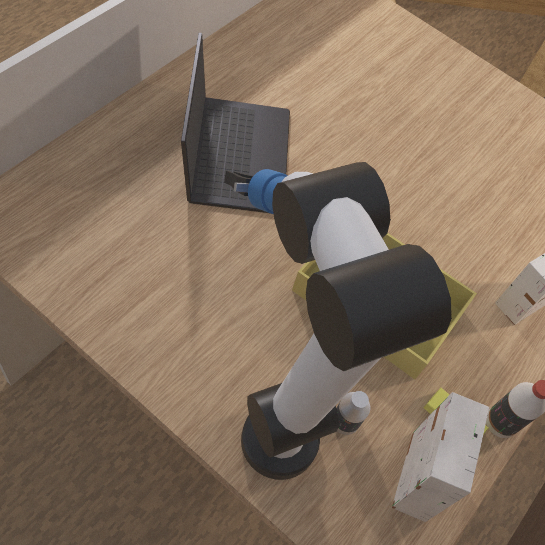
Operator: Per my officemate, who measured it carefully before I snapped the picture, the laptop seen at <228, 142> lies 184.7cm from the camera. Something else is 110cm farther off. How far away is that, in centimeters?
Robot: 294.7cm
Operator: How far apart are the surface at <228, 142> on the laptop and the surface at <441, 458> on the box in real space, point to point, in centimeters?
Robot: about 99.4cm
